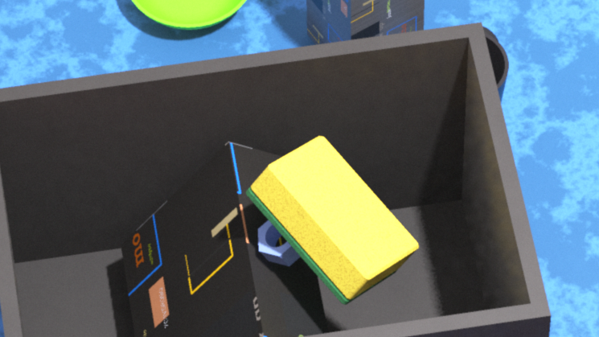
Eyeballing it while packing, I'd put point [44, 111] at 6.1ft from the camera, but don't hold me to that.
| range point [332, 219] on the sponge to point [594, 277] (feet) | 1 |
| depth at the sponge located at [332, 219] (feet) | 8.3 |
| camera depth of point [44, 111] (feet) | 8.6 |
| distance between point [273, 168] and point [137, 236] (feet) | 0.7 |
